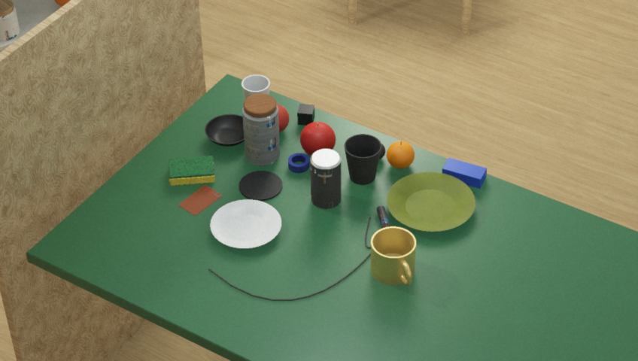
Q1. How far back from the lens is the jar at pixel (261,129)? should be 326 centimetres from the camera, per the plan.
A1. About 300 centimetres from the camera.

